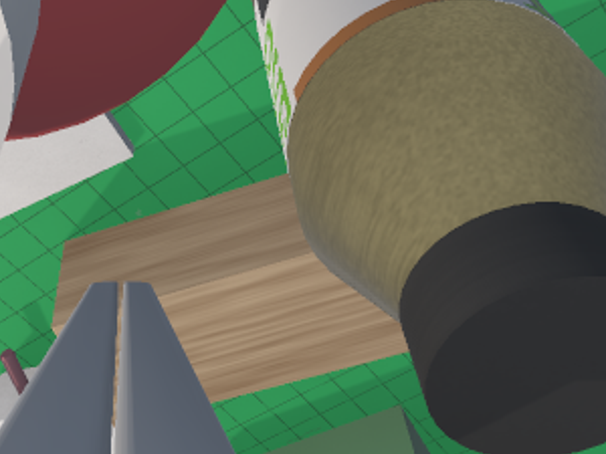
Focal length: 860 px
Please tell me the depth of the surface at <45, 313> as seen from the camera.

~25.3 cm

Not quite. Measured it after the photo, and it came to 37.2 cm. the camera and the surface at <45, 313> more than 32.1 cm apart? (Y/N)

Y

